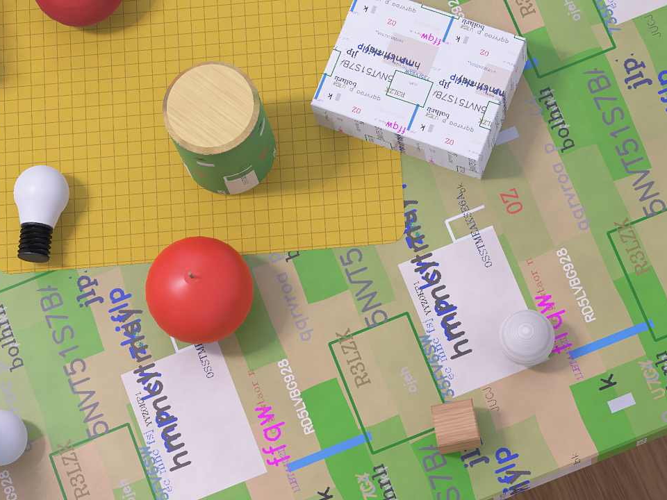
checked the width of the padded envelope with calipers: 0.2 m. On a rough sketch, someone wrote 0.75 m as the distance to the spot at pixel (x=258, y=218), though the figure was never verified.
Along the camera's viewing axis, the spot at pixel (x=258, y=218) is 1.89 m out.
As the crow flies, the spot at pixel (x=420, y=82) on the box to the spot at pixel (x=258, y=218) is 0.17 m.
